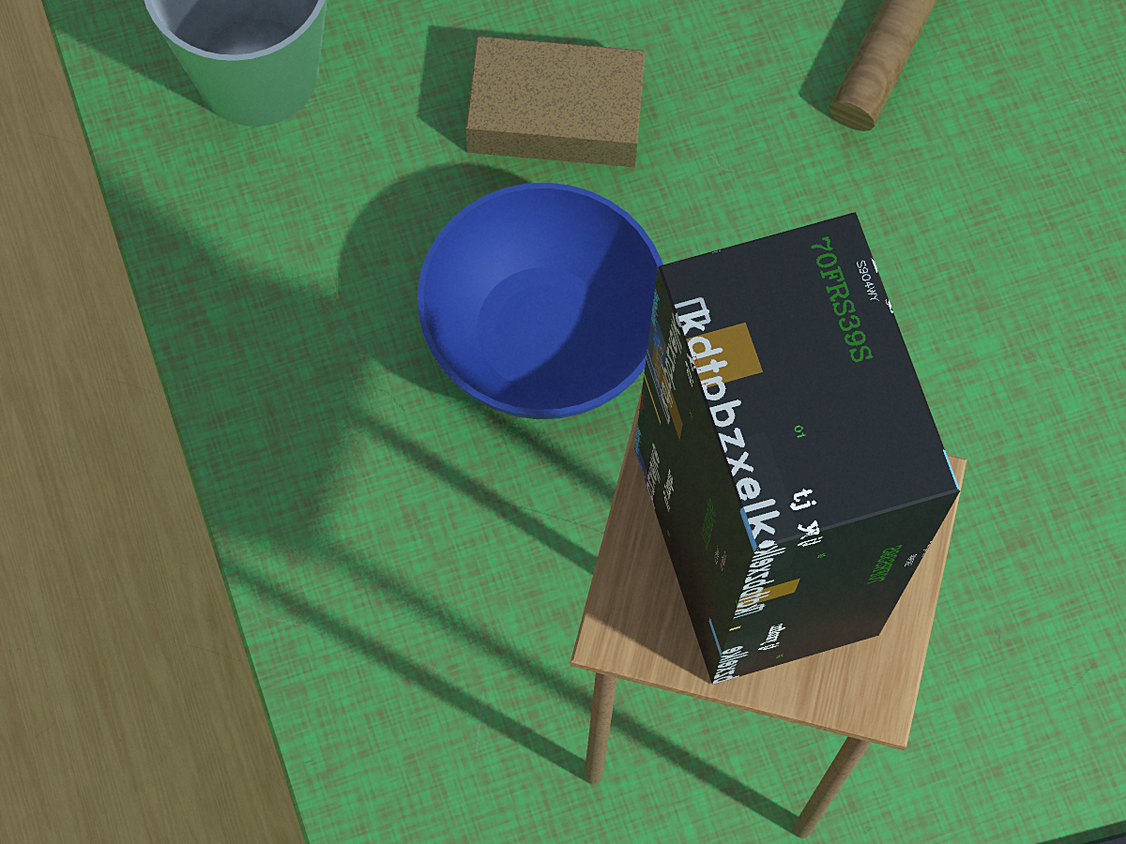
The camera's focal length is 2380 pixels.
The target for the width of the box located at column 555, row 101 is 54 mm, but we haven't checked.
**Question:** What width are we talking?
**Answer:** Approximately 58 mm.

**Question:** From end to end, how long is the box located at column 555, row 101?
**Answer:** Somewhere around 84 mm.

